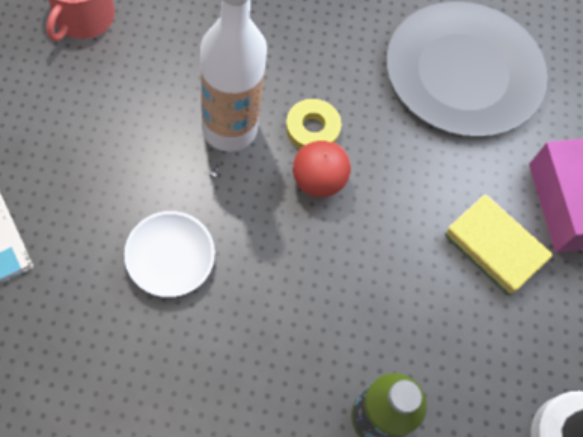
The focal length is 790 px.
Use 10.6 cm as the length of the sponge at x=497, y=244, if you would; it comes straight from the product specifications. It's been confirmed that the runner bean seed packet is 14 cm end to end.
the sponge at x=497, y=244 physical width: 7.5 cm.
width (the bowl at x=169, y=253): 10.9 cm.
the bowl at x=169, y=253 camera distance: 99.6 cm.
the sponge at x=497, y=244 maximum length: 10.6 cm.
